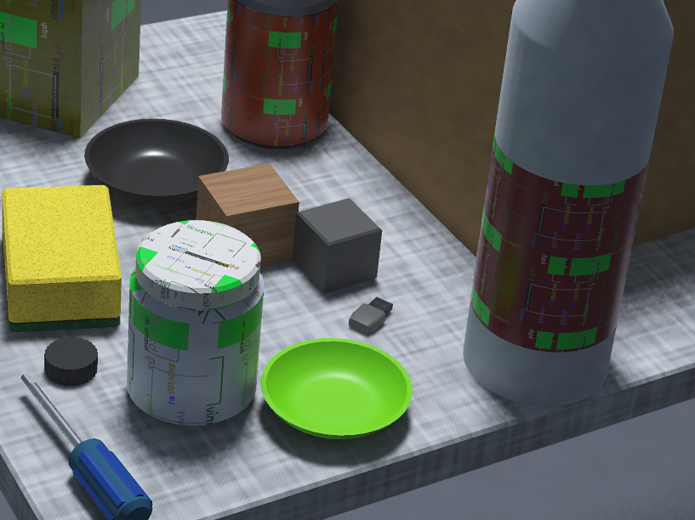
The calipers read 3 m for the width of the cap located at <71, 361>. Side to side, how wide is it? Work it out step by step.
3 m can't be right, so I'll go by the picture.
Distance: about 109.6 cm
Edges: (44, 361), (97, 361)
Size in pixels = 97 - 44 = 53 px
Focal length: about 1950 px
True size = distance * size in pixels / focal length = 109.6 * 53 / 1950 = 3.0 cm
